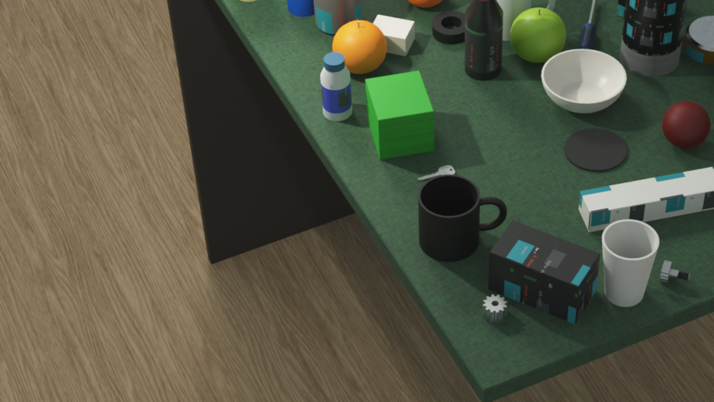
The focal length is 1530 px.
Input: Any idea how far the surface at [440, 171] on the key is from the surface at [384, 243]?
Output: Approximately 15 cm.
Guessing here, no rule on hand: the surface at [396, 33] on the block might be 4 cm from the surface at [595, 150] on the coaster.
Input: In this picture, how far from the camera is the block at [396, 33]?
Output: It's 233 cm away.
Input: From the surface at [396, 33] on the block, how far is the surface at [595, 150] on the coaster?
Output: Just about 37 cm.
